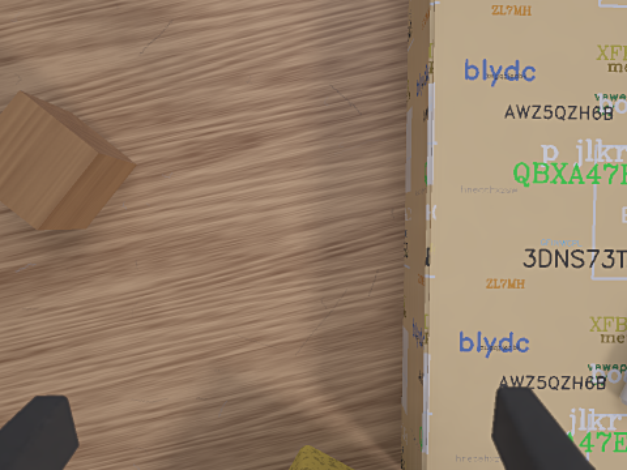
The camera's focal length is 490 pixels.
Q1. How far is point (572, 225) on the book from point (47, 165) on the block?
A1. 144 mm

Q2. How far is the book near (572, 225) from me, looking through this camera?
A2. 127 mm

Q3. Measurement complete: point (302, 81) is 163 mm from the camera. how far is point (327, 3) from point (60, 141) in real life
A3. 94 mm

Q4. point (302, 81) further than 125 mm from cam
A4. Yep

